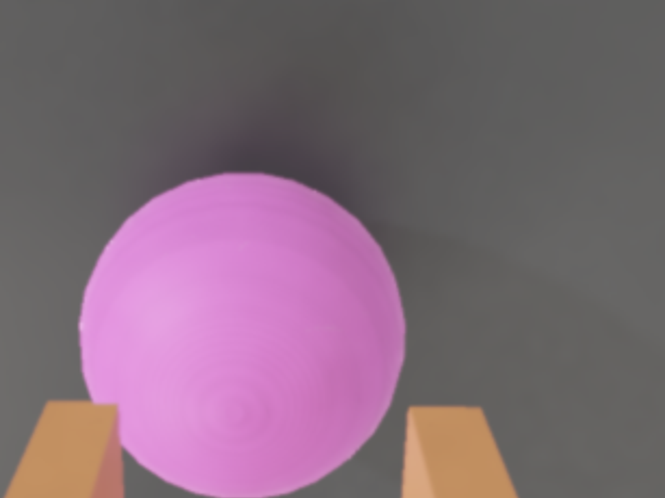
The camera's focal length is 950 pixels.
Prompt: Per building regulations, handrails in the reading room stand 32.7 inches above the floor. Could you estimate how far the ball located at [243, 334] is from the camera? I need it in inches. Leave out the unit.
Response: 5.5

